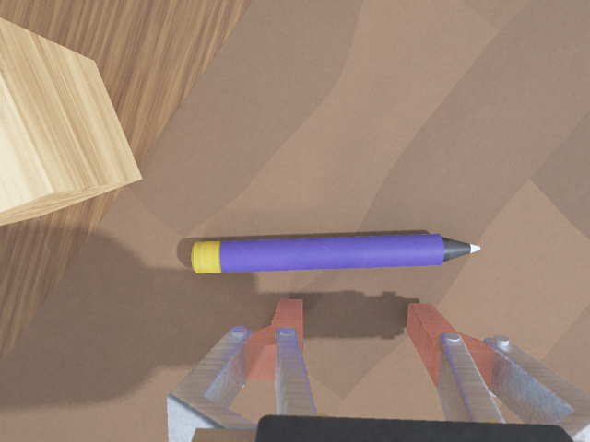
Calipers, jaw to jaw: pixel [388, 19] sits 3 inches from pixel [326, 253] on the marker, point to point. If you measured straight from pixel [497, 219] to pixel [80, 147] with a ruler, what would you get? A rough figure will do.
5 inches.
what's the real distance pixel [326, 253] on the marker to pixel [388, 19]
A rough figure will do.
3 inches.
